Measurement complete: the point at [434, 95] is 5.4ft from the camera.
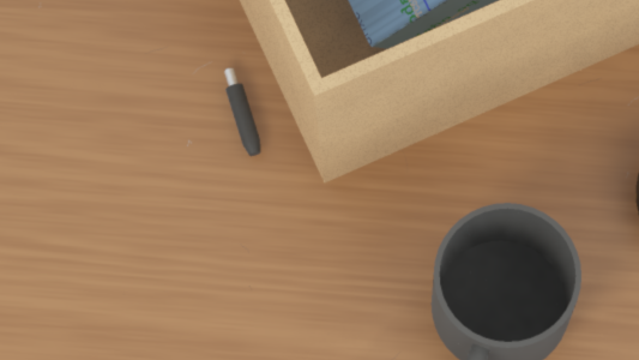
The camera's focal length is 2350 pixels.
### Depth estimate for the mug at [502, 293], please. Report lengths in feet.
5.6

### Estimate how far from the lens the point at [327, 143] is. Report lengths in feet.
5.4

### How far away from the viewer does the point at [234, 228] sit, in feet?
5.7

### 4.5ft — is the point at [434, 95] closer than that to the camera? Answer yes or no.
No.

